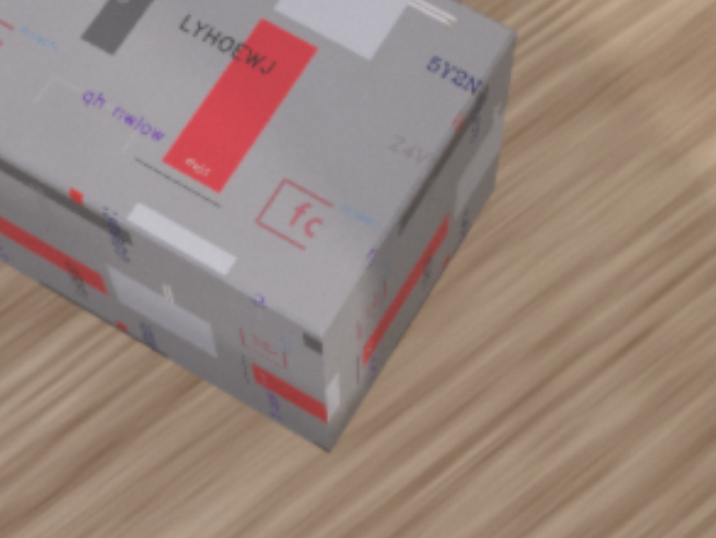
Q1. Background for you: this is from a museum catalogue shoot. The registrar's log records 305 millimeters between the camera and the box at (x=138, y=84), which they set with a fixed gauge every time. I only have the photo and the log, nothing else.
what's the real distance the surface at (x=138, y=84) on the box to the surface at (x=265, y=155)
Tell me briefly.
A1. Straight line: 24 millimeters.

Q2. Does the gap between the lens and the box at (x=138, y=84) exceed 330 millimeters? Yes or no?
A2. no

